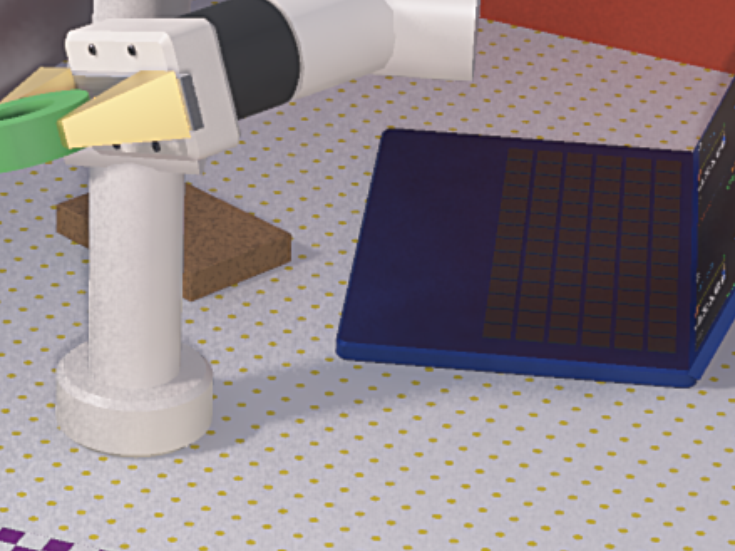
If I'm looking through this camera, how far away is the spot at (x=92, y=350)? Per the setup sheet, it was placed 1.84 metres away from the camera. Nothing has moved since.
1.84 metres
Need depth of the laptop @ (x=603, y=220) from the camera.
2.1 metres
